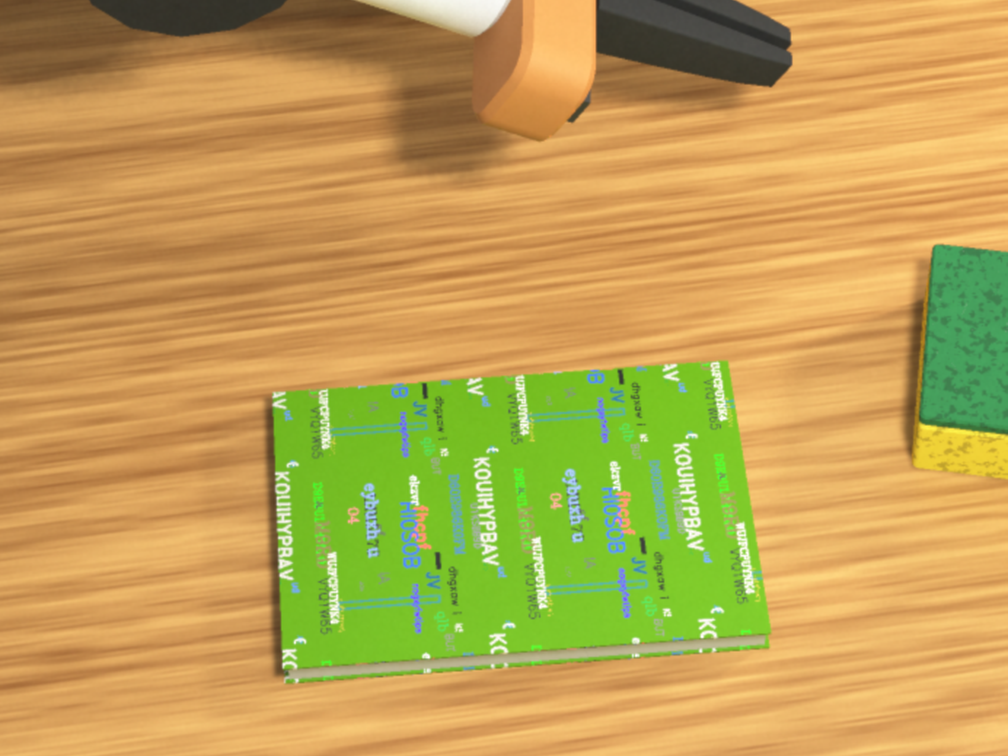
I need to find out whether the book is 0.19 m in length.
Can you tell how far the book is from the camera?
1.23 m
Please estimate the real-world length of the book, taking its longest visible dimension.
0.2 m
